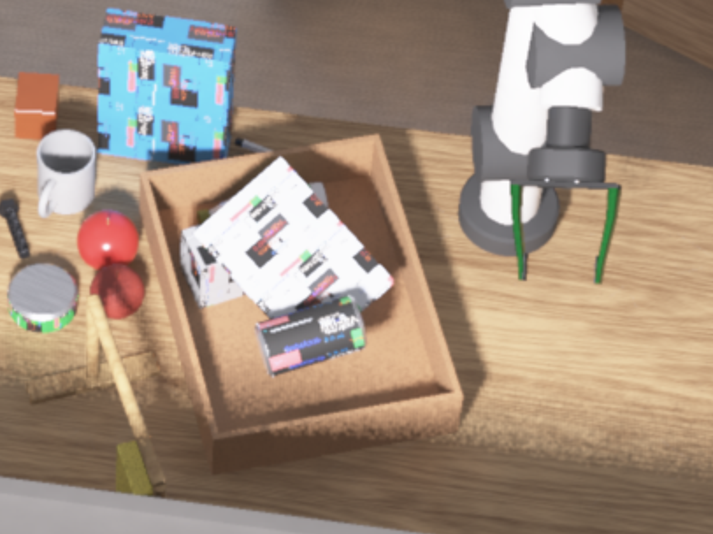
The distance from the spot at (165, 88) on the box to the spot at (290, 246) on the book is 0.26 metres.
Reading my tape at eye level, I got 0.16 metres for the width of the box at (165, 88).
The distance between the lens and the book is 4.54 metres.
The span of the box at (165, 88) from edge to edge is 0.16 metres.
